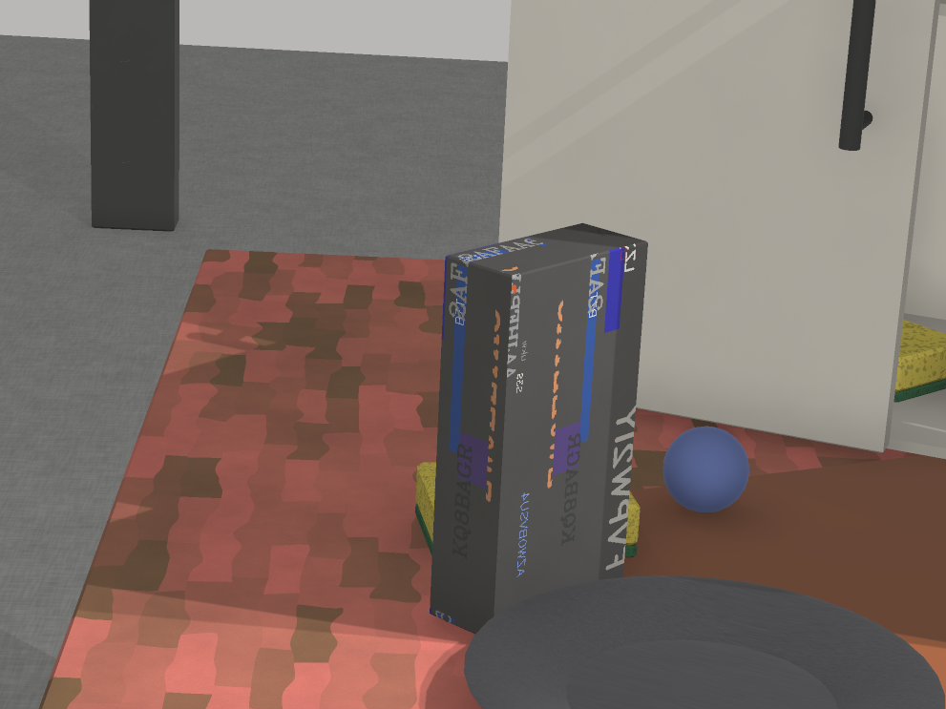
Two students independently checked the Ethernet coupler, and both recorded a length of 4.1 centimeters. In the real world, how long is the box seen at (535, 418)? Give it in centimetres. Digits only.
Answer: 15.7
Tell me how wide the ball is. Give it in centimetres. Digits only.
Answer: 4.2
